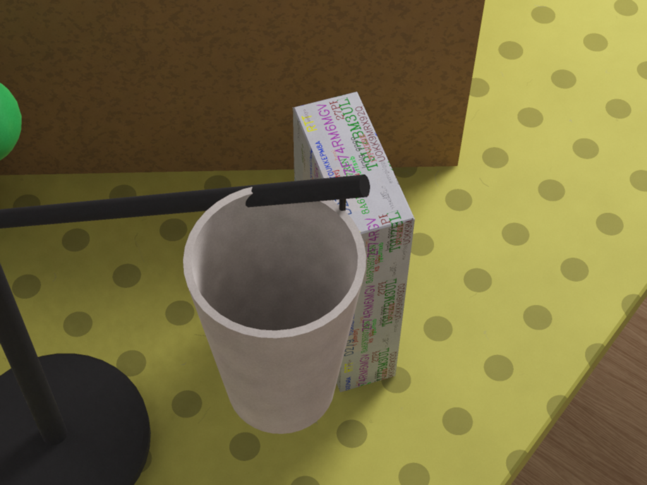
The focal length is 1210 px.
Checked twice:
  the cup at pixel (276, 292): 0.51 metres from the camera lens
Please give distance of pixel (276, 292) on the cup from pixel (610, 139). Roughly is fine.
0.43 metres
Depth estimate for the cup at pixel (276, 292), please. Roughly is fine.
0.51 metres
